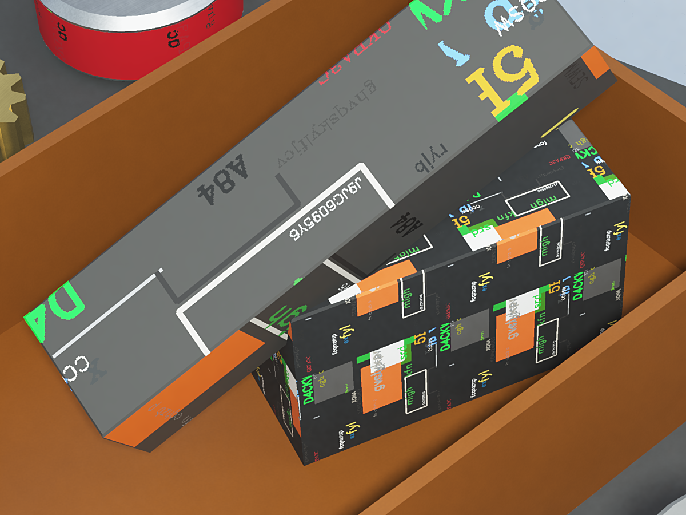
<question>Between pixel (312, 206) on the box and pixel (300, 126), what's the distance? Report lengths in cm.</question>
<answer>2.6 cm.</answer>
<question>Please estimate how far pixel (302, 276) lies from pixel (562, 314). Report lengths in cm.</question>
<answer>12.2 cm.</answer>
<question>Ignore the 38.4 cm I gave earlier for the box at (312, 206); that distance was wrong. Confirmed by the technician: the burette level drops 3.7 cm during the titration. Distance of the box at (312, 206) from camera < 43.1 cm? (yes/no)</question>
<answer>No.</answer>
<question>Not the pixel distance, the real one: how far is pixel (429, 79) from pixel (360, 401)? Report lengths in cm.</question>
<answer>12.5 cm.</answer>
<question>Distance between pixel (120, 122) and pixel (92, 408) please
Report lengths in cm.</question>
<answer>13.3 cm.</answer>
